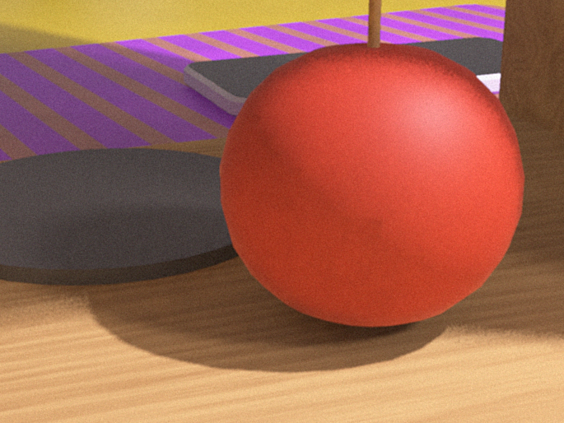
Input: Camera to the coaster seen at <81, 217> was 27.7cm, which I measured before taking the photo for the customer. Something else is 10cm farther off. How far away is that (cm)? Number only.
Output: 37.7
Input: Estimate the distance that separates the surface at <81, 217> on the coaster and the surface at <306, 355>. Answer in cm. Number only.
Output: 8.8
